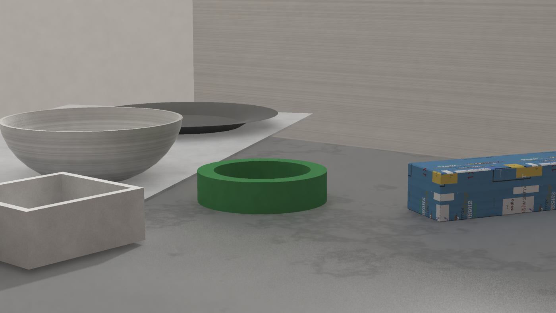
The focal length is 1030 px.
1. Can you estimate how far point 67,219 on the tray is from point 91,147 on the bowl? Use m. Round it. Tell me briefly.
approx 0.19 m
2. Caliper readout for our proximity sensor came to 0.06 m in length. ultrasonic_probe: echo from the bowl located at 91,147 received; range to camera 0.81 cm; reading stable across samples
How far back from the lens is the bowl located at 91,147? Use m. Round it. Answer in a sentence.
Roughly 0.81 m. The 0.81 cm figure must have the wrong number or unit.
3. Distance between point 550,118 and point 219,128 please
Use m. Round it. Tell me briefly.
approx 0.4 m
